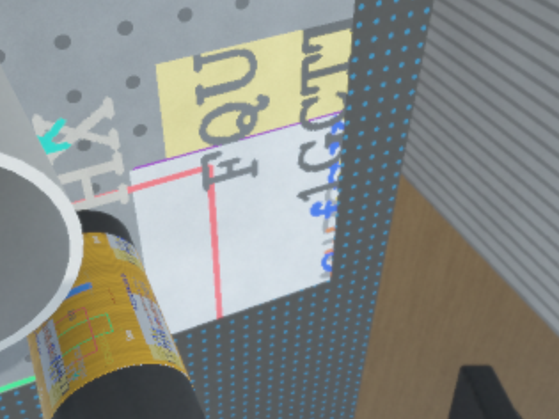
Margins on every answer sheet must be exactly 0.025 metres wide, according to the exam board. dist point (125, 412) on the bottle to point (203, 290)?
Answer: Looks like 0.136 metres.
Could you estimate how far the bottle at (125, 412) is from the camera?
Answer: Approximately 0.212 metres.
